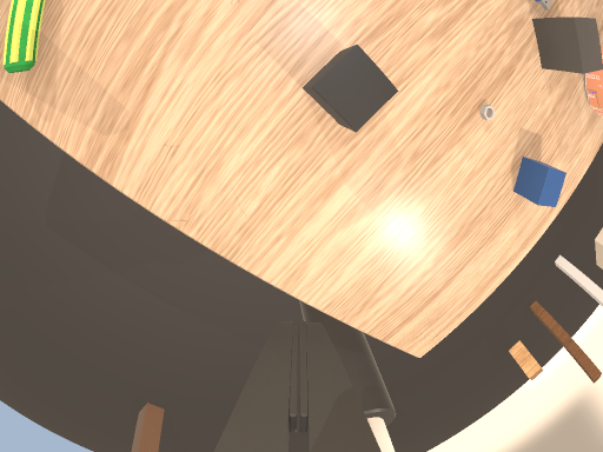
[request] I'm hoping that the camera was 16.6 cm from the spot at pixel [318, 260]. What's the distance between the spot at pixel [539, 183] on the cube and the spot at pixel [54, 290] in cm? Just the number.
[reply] 172.1
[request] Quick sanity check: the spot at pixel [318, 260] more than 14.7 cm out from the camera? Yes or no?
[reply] Yes
